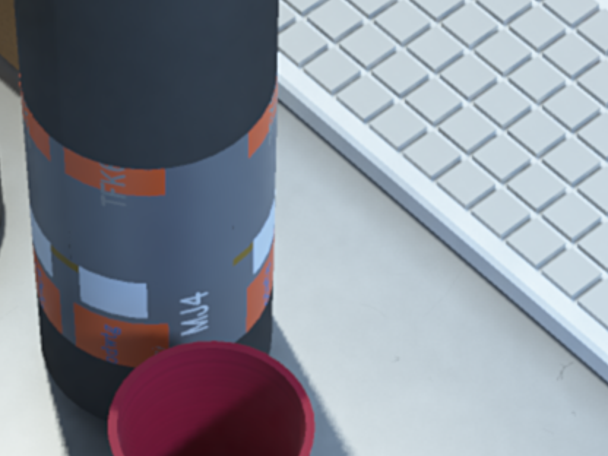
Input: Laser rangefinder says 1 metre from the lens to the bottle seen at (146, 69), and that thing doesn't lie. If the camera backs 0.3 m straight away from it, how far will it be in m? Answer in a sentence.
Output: It works out to 1.3 m.
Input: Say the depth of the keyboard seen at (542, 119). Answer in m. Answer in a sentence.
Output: The keyboard seen at (542, 119) has a depth from the camera of 1.227 m.
